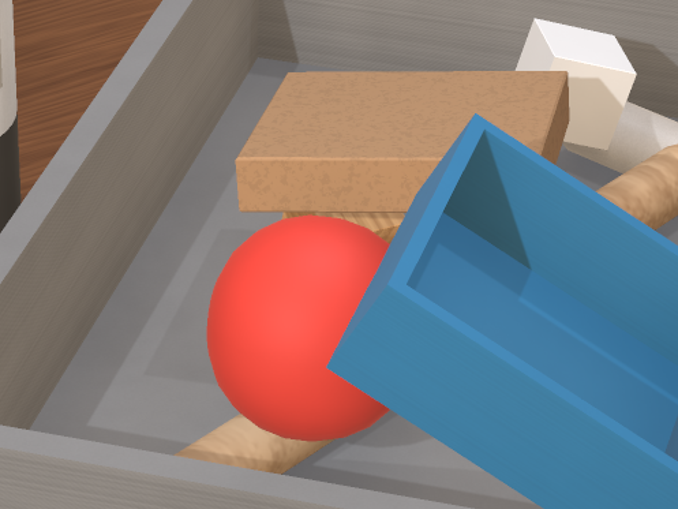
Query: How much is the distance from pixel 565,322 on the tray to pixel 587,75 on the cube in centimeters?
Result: about 18 centimeters
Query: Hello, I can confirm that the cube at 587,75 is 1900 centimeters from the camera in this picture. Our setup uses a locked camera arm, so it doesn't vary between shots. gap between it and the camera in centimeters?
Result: I think there's been a mix-up: it looks like 112.5 centimeters, not 1900 centimeters.
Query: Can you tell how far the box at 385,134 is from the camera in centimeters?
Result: about 103.9 centimeters
